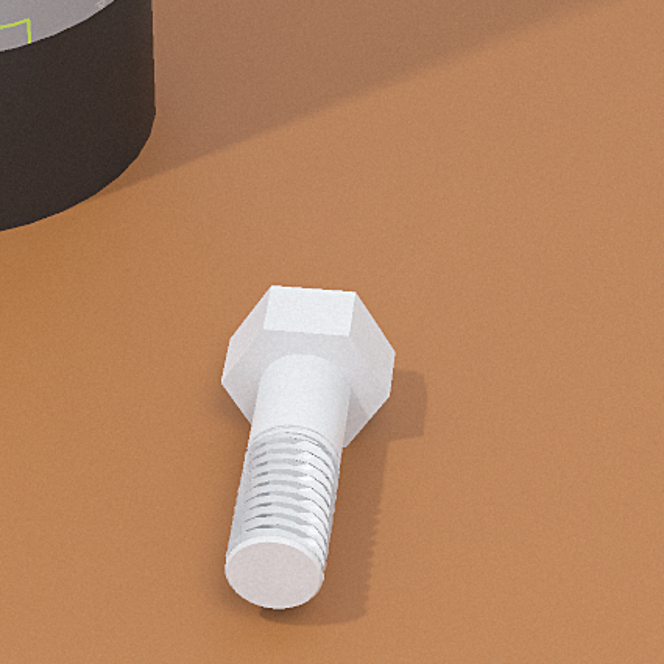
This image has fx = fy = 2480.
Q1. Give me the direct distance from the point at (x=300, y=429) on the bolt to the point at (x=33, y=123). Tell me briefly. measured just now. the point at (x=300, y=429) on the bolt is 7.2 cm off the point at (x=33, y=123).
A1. Using the given value, 7.2 cm.

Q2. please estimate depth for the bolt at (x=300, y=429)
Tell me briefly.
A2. It's 29.8 cm away.

